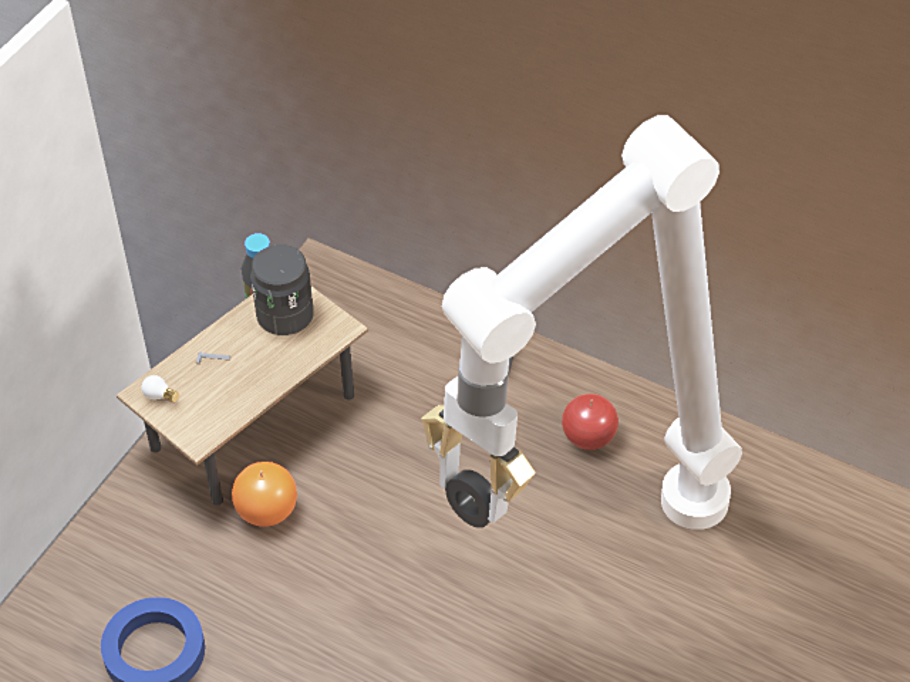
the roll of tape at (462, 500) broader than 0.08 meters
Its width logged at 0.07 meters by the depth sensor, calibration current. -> No.
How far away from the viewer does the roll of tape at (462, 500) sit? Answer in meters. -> 2.55
